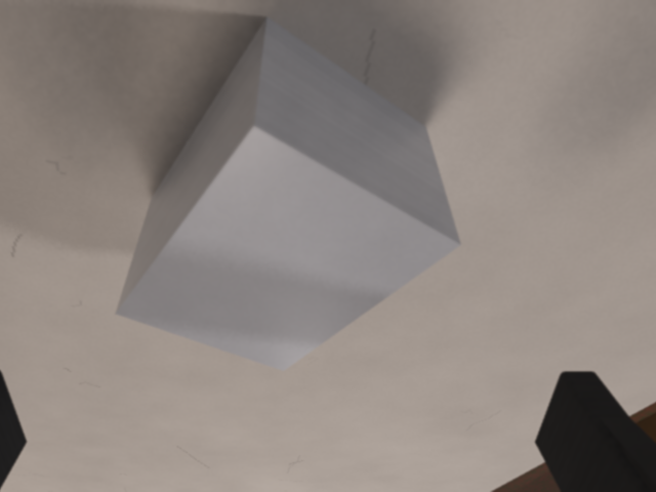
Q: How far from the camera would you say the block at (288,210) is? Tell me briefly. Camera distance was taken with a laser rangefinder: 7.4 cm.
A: It's 7.4 cm, as stated.
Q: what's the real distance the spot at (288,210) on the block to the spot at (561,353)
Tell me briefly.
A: It comes to 14.1 cm.
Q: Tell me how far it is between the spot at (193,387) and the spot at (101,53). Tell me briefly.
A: Straight line: 13.7 cm.
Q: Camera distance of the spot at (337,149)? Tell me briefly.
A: Depth: 7.3 cm.
